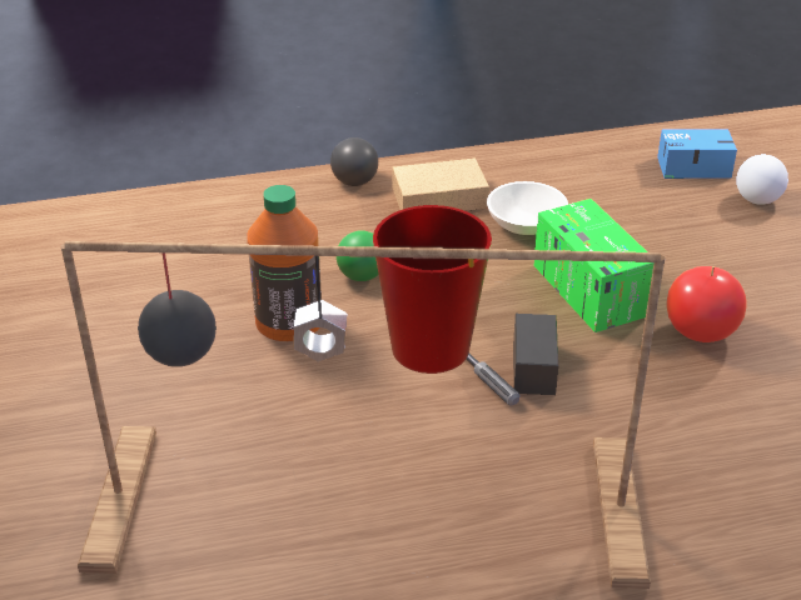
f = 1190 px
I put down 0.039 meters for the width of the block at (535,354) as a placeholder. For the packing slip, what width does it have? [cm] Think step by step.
Depth ~ 110.6 cm
Edges: (513, 354), (557, 354)
Span in the image = 557 - 513 = 44 px
Physical span = depth * span in the image / focal length = 110.6 * 44 / 1190 = 4.1 cm
